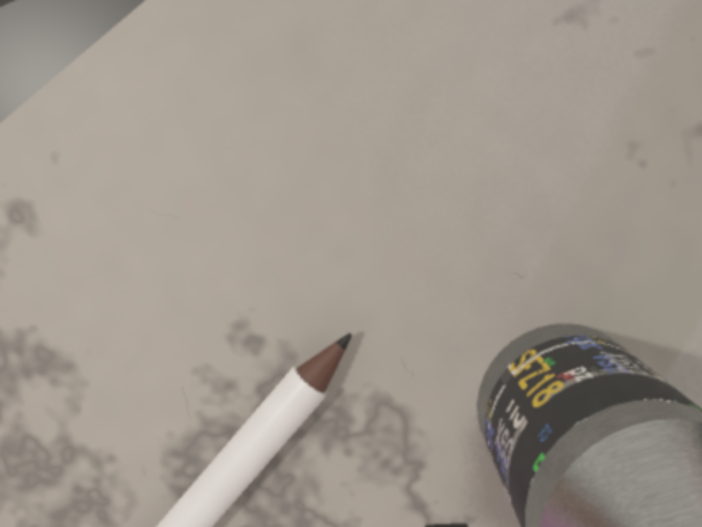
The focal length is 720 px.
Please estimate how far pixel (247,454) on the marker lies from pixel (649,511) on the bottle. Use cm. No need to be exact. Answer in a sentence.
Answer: As the crow flies, pixel (247,454) on the marker to pixel (649,511) on the bottle is 13cm.
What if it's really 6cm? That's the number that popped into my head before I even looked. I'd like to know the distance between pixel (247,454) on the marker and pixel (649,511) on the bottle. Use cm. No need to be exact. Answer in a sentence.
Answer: The segment joining pixel (247,454) on the marker and pixel (649,511) on the bottle has a length of 13cm.
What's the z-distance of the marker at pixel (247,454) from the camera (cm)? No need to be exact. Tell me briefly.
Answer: The marker at pixel (247,454) is at a depth of 22cm.
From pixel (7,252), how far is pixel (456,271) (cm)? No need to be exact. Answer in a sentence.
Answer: The direct distance between pixel (7,252) and pixel (456,271) works out to 14cm.
